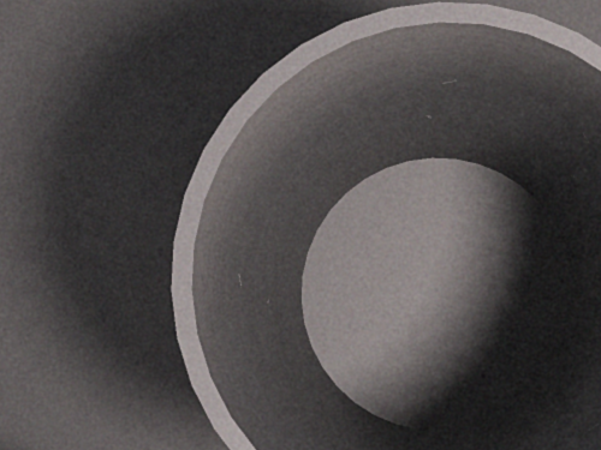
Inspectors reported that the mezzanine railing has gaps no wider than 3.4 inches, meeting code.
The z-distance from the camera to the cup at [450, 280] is 15.4 inches.
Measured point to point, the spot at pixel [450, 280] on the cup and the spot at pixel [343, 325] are 0.9 inches apart.
